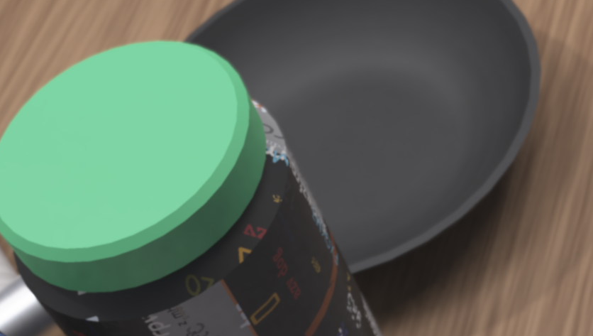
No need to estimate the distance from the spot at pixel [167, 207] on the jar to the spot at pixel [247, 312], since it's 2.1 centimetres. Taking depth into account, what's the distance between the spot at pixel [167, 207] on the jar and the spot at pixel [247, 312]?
2.1 centimetres.

